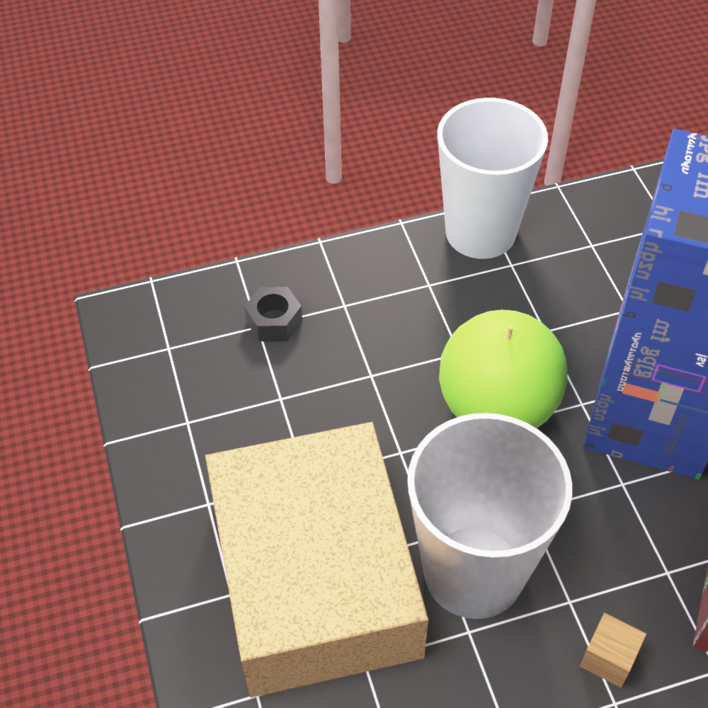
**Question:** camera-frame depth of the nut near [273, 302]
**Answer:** 73.8 centimeters.

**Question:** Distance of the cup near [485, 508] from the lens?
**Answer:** 62.9 centimeters.

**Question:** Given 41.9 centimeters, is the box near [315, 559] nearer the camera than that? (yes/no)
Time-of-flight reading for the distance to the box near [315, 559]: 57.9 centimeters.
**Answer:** No.

